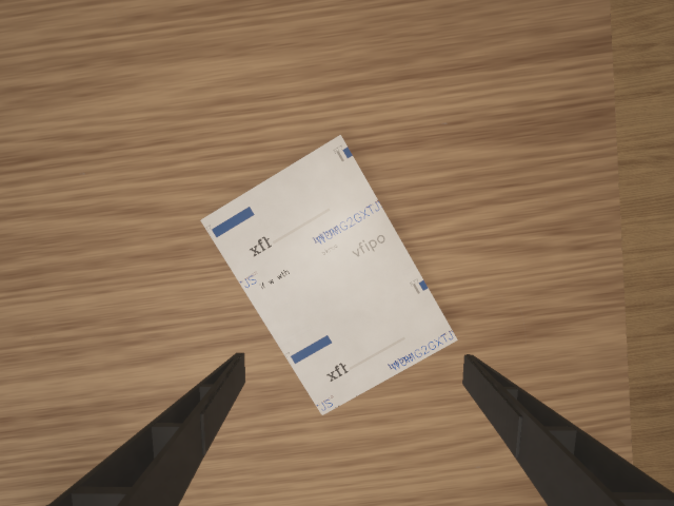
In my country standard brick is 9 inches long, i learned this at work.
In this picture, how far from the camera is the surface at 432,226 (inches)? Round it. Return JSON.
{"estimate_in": 10}
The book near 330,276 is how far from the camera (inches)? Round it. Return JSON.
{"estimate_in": 10}
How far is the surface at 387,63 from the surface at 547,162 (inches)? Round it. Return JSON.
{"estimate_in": 6}
